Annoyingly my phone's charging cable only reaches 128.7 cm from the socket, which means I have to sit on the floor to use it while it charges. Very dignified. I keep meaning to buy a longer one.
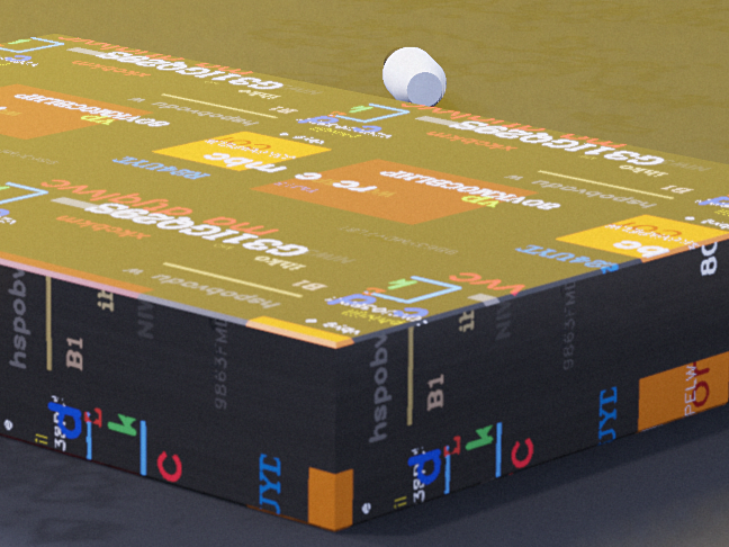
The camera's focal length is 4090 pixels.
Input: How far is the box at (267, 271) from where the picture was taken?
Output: Roughly 79.9 cm
